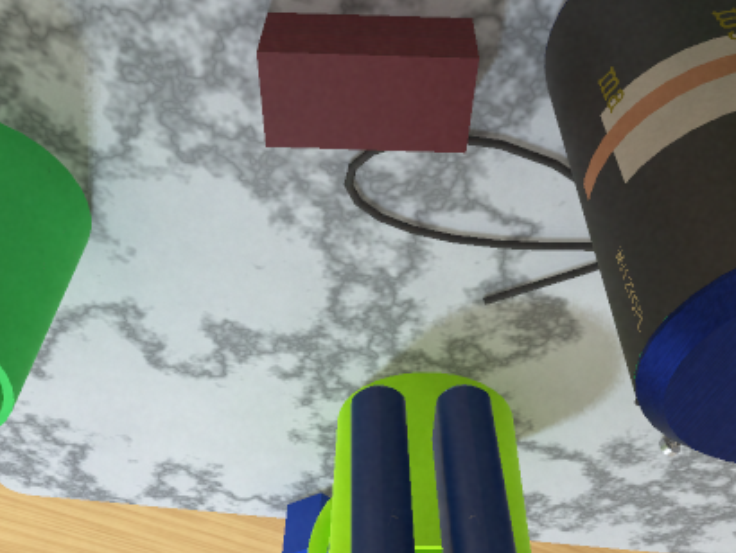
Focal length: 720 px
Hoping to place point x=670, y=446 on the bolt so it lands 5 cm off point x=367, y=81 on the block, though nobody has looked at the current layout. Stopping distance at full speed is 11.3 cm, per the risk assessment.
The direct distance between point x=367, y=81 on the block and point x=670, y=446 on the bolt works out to 26 cm.
